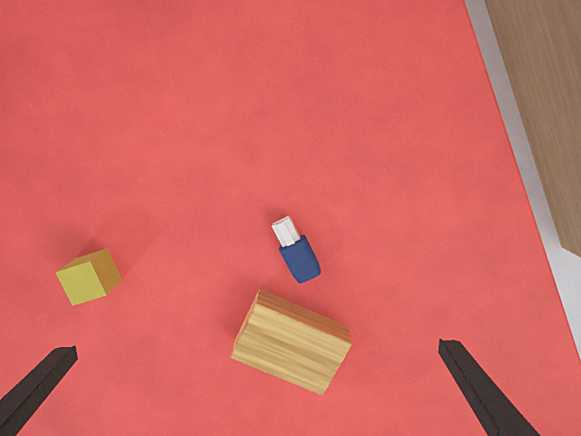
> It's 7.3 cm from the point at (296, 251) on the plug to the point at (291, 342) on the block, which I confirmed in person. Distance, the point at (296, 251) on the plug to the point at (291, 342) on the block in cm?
7.3 cm
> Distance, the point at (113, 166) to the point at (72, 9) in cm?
11.1 cm
